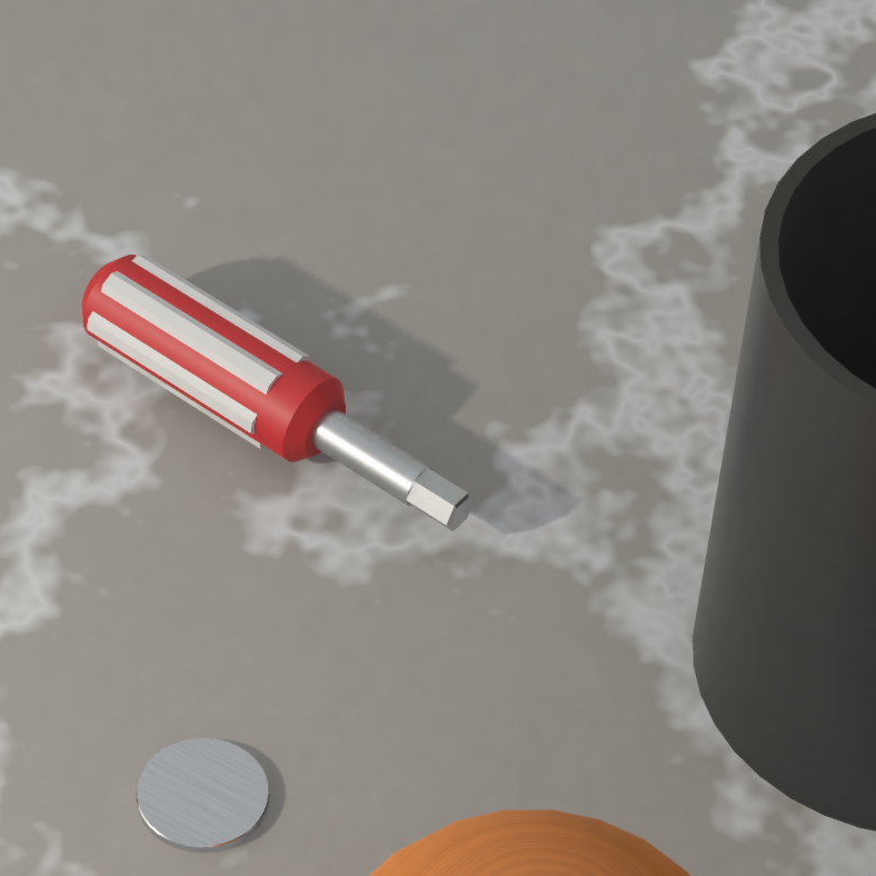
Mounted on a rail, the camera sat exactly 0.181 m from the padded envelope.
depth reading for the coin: 0.598 m
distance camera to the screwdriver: 0.641 m
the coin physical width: 0.023 m
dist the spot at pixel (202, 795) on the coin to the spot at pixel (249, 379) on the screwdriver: 0.087 m
